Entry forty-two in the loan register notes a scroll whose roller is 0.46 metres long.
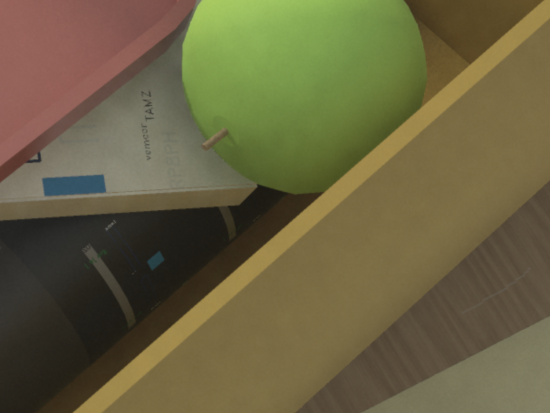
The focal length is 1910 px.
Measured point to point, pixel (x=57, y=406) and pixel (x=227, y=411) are 0.098 metres apart.
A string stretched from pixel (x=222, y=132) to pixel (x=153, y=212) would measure 0.068 metres.
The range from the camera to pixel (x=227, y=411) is 0.647 metres.
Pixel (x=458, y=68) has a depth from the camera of 0.782 metres.
